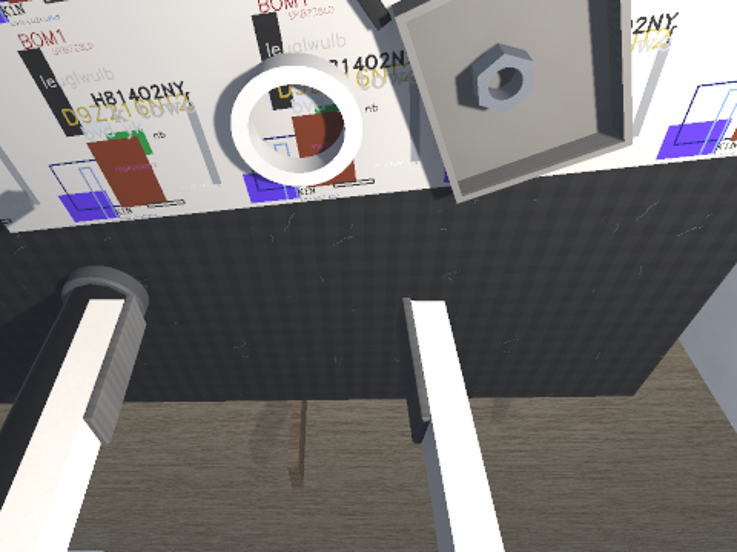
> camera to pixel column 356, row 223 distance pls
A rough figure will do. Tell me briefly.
Somewhere near 19in.
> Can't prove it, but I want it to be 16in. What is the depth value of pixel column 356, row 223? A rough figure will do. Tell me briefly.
Roughly 19in from the viewpoint.
